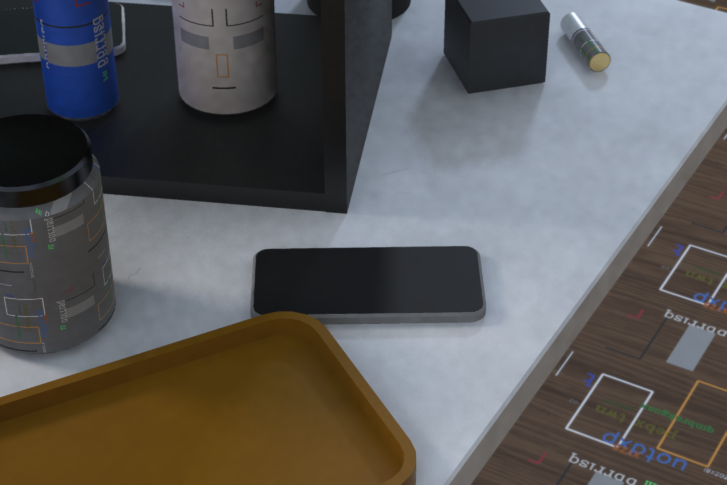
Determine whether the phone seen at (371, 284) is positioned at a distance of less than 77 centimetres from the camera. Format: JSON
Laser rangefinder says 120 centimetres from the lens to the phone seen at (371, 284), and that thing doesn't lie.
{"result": false}
